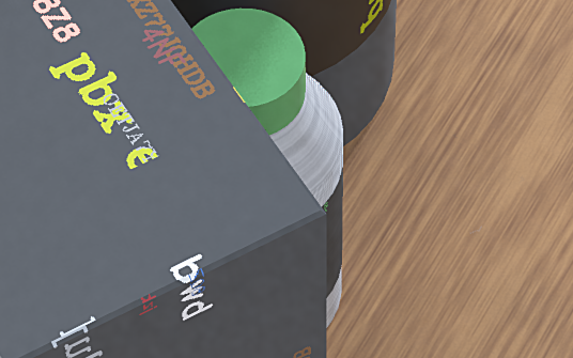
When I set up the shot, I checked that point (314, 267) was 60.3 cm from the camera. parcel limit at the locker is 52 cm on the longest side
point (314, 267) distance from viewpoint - 60.3 cm
